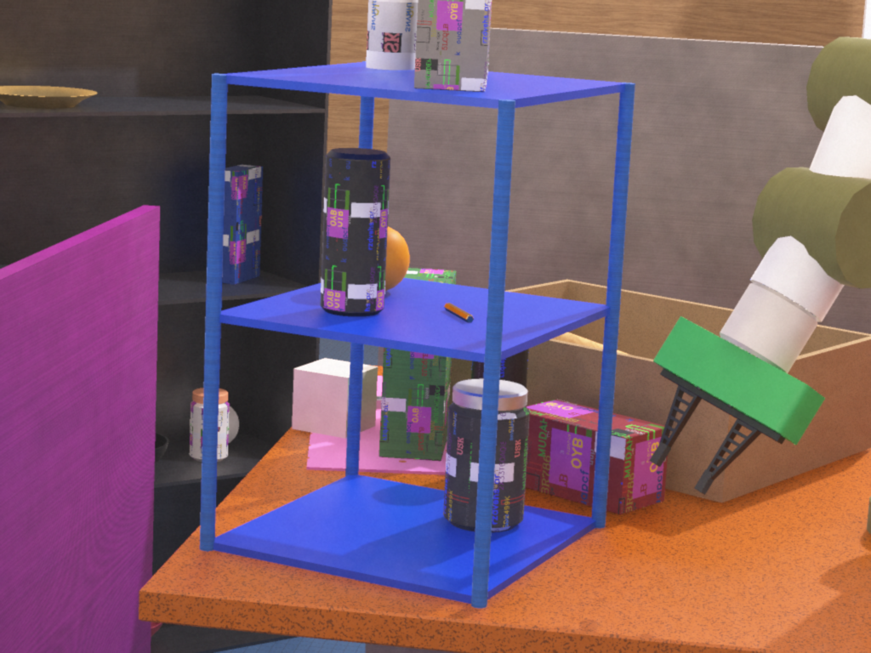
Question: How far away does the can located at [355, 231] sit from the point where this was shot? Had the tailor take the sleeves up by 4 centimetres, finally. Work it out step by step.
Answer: Actual span ≈ 5.1 cm
Edge pixels: (323, 231), (386, 233)
Span in the image = sqrt((386 - 323)^2 + (233 - 231)^2) = 63 px
Focal length ≈ 2000 px
Distance = focal length * actual span / span in the image = 2000 * 5.1 / 63 = 161.9 cm
